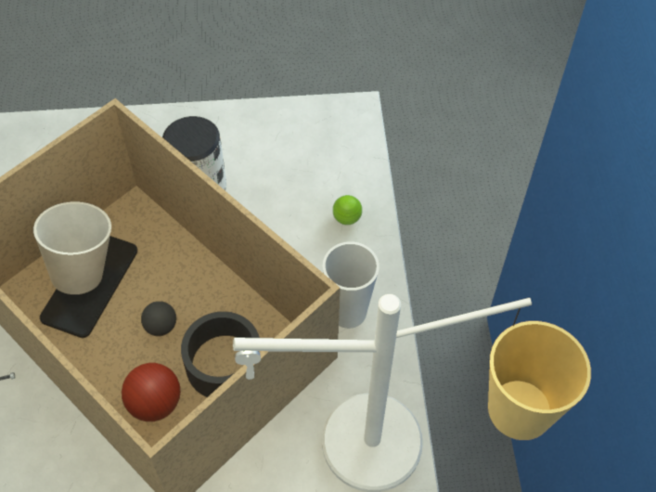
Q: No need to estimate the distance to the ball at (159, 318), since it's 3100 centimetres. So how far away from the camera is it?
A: I think there's been a mix-up: it looks like 110.8 centimetres, not 3100 centimetres.
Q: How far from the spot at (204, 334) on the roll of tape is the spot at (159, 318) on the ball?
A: ~5.8 centimetres
